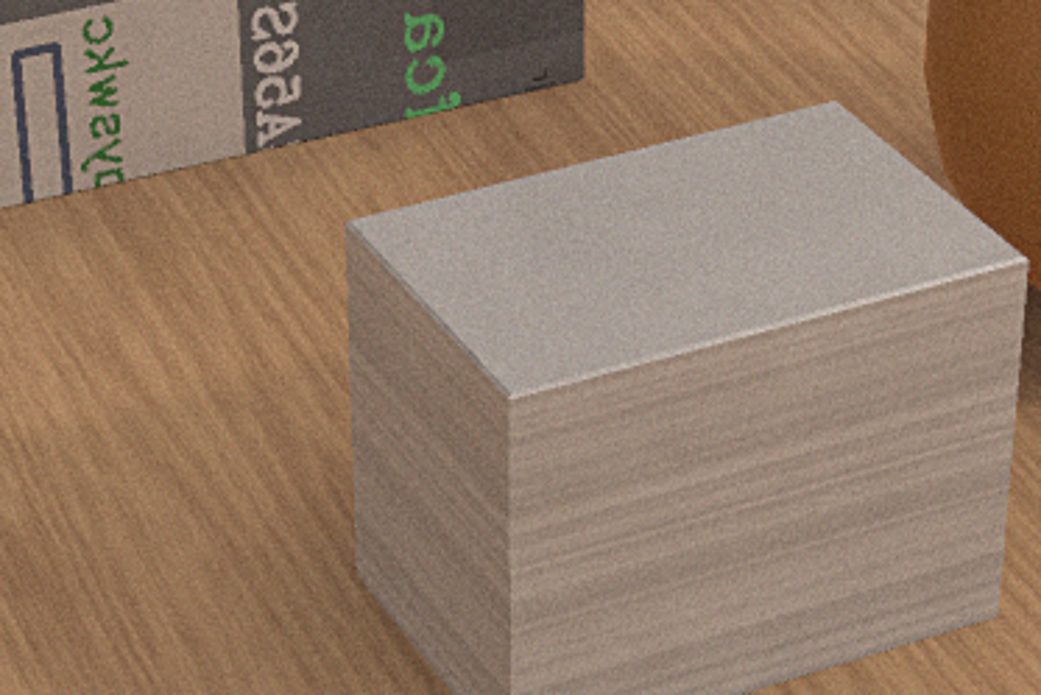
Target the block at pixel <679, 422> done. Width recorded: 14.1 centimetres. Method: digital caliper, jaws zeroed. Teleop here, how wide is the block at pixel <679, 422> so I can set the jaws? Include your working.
Real span = 14.1 cm, as given
So the width is 14.1 cm.
